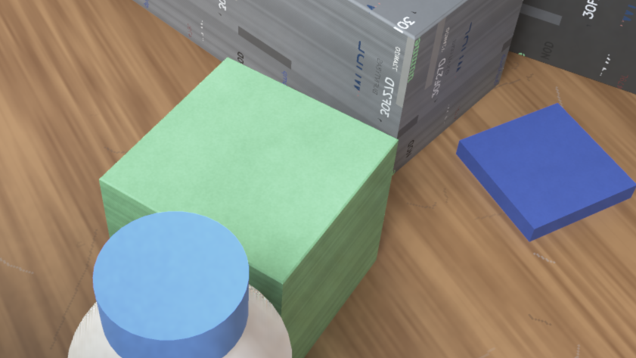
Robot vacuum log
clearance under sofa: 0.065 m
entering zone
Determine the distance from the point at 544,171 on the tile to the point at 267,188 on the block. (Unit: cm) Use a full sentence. Measured in 3D, the distance from the point at 544,171 on the tile to the point at 267,188 on the block is 12.6 centimetres.
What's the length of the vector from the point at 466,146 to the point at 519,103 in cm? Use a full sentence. In the real scene, the point at 466,146 and the point at 519,103 are separated by 4 centimetres, point to point.
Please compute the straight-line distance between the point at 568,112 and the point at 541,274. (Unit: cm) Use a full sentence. The Euclidean distance from the point at 568,112 to the point at 541,274 measures 8 centimetres.
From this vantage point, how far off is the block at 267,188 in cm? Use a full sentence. Along the camera's viewing axis, the block at 267,188 is 25.5 centimetres out.
